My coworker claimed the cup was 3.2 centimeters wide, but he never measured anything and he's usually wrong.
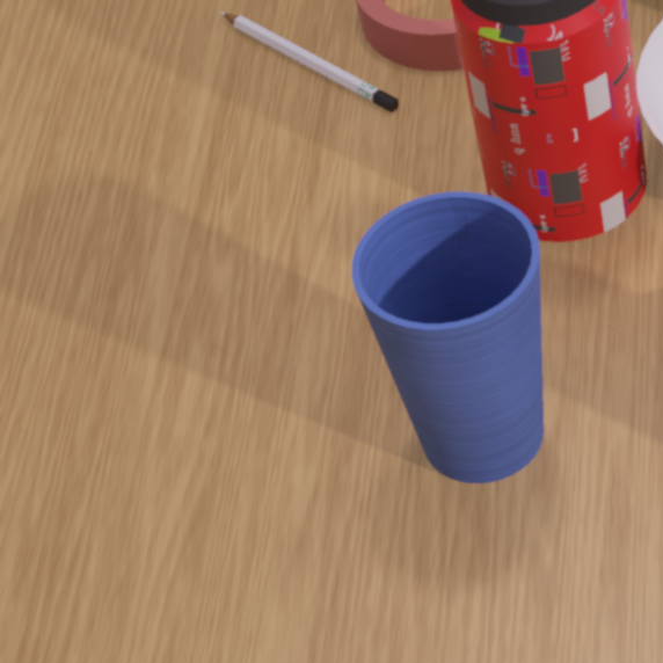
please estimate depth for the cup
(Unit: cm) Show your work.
Physical size ≈ 6.5 cm
Opposite edges: (376, 340), (540, 335)
Size in the image = √((540 - 376)² + (340 - 335)²) = 164 px
Focal length ≈ 2300 px
Distance from the camera = focal length × physical size / size in the image = 2300 × 6.5 / 164 = 91.2 cm
